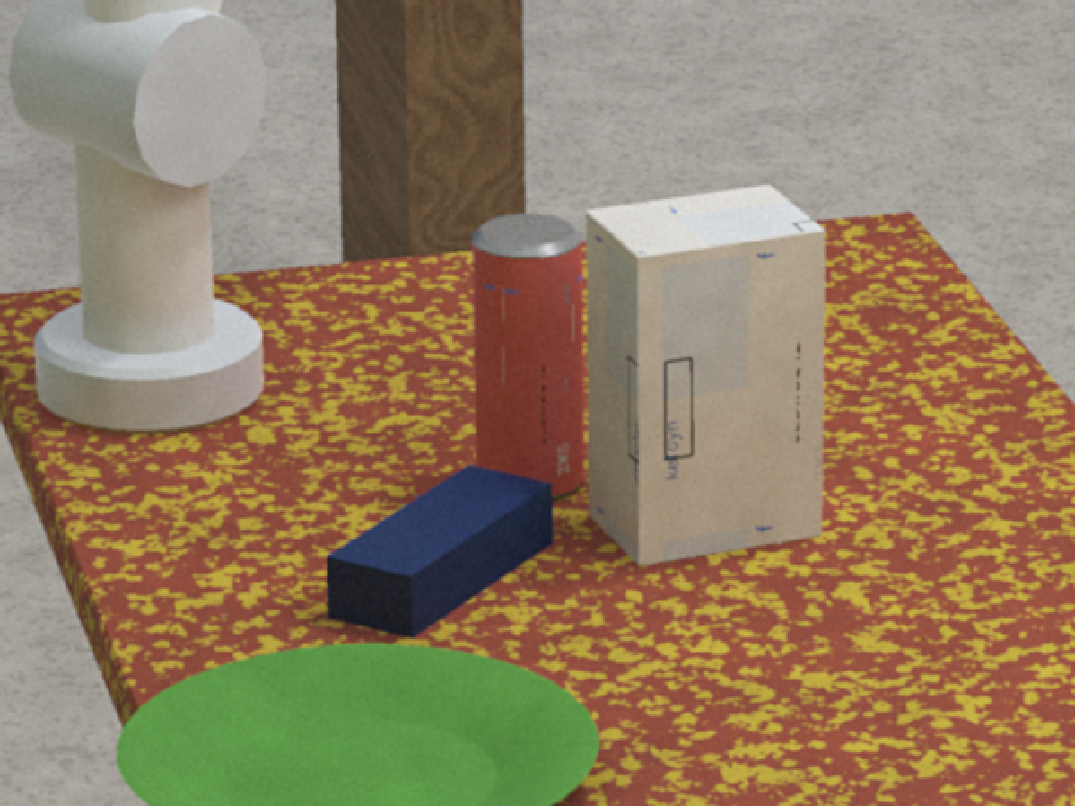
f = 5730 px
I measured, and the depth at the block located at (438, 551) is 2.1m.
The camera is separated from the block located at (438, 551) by 2.1m.
